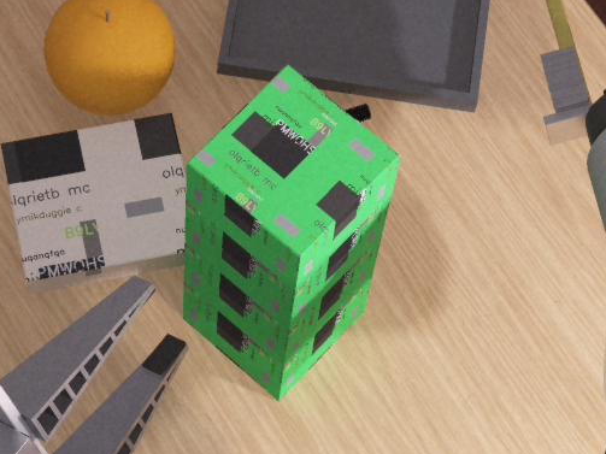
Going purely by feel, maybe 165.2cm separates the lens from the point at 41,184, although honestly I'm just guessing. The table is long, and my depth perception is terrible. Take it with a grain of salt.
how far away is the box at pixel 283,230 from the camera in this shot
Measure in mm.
989
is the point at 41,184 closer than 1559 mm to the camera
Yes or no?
Yes
